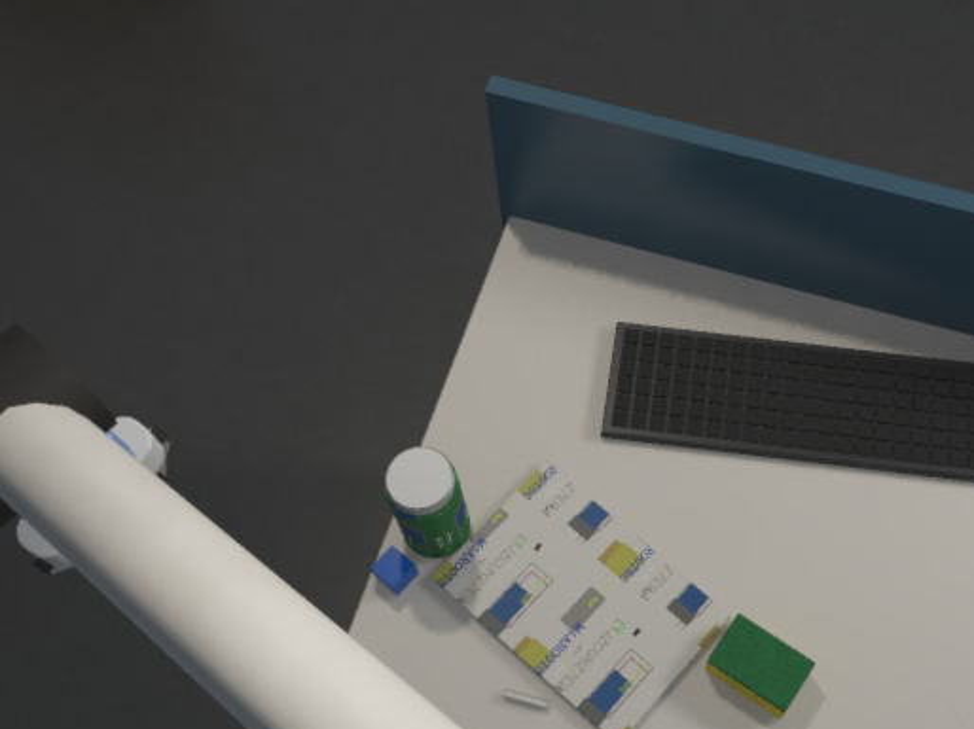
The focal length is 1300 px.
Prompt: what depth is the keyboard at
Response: 134 centimeters

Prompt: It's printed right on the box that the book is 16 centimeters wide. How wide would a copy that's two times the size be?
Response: 32 centimeters

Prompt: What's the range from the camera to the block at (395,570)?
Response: 123 centimeters

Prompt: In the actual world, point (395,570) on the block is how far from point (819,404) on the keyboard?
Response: 45 centimeters

